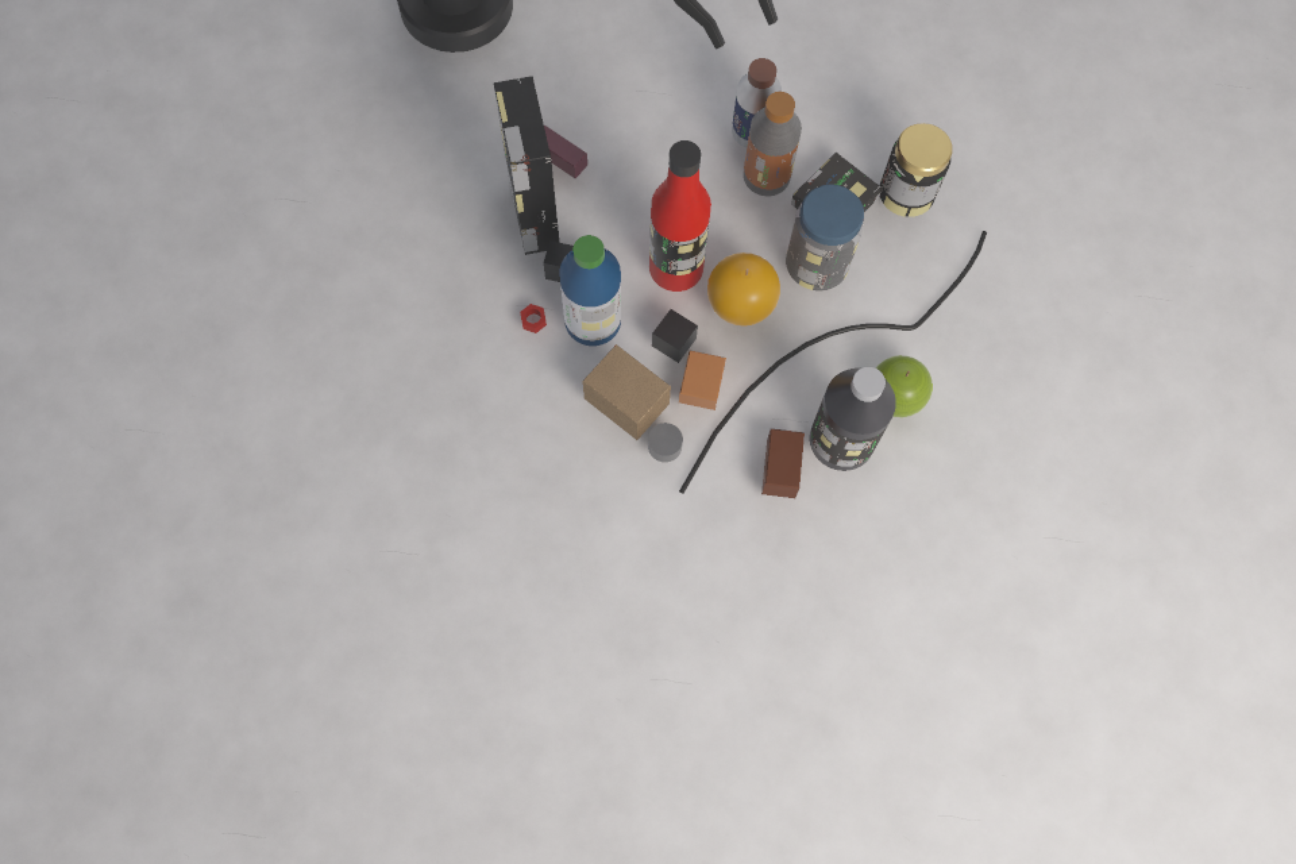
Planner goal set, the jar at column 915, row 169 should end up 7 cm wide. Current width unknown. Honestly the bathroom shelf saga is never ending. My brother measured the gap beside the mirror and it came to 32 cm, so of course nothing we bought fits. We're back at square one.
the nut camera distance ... 141 cm
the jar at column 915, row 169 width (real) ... 6 cm
